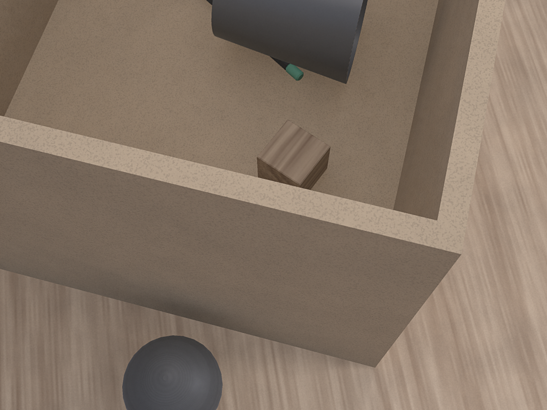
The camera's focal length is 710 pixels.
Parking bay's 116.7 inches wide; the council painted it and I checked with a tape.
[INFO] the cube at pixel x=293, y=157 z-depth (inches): 17.8
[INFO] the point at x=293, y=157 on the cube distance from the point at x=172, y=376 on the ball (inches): 6.2
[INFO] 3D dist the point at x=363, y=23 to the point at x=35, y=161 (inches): 13.2
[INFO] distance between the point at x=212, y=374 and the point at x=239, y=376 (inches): 1.8
